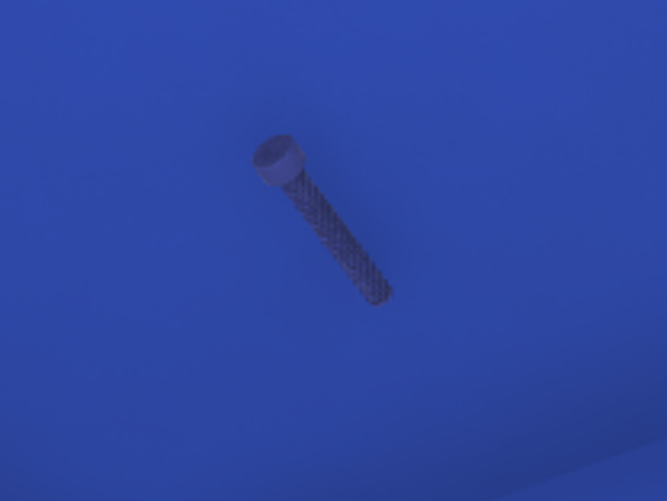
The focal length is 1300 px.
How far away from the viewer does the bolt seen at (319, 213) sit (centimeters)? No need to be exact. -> Its depth is about 17 centimeters.
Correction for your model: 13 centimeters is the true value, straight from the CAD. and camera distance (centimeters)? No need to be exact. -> That's given as 13 centimeters.
